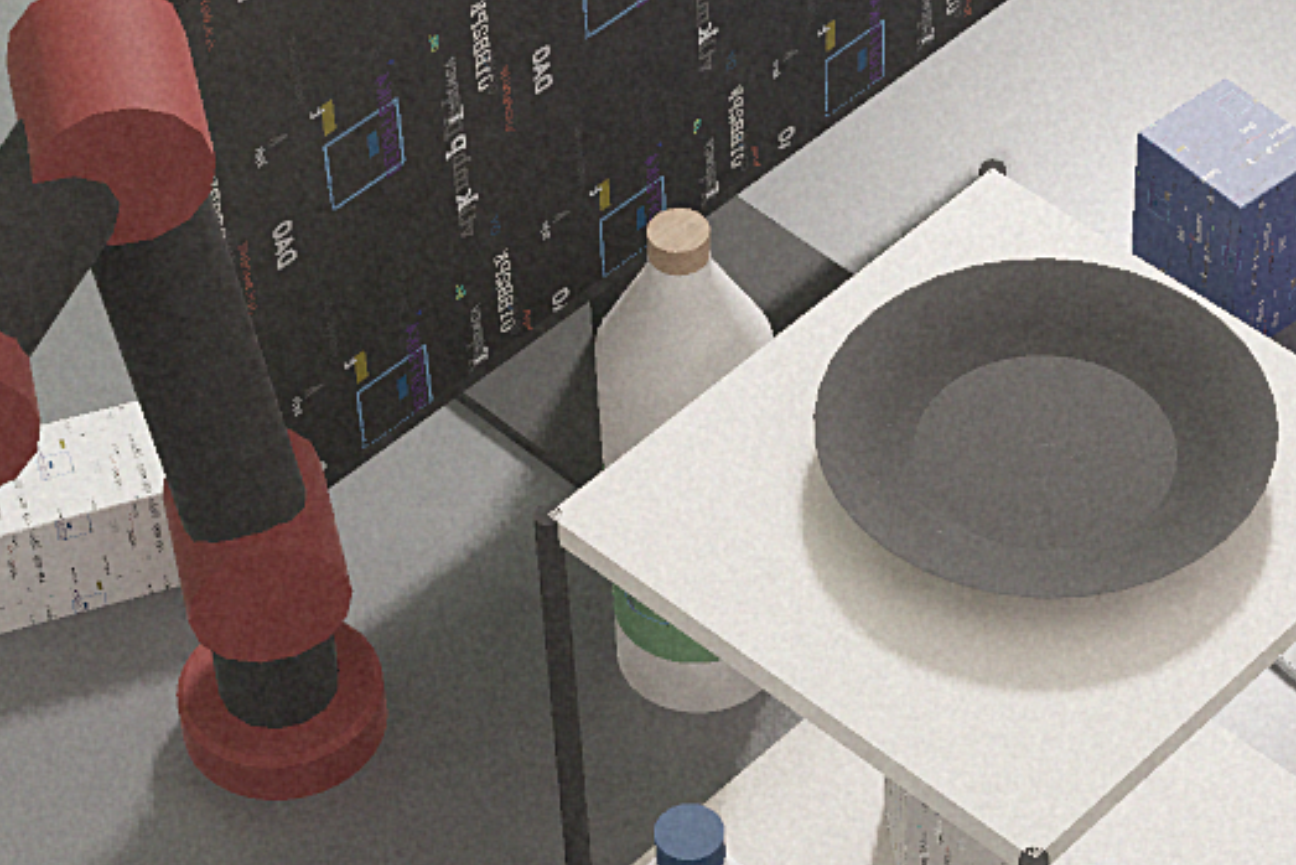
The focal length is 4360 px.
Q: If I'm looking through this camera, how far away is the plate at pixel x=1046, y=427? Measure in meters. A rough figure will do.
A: 2 metres
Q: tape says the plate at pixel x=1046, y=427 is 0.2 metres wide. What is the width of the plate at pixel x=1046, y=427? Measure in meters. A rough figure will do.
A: 0.2 metres
